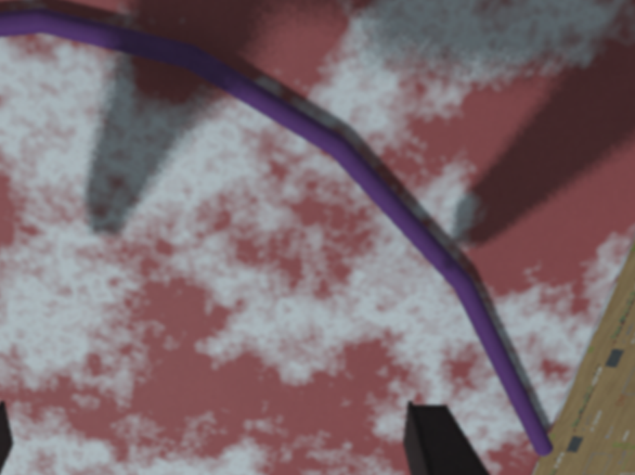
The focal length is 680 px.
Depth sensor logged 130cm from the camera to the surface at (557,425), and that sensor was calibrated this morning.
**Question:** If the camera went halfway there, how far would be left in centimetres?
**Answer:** 65cm

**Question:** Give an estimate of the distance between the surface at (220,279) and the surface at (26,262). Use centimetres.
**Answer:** Roughly 4.1cm

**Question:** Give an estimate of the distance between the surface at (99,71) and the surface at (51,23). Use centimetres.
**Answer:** Roughly 1.2cm

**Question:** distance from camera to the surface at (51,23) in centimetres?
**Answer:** Roughly 11.1cm

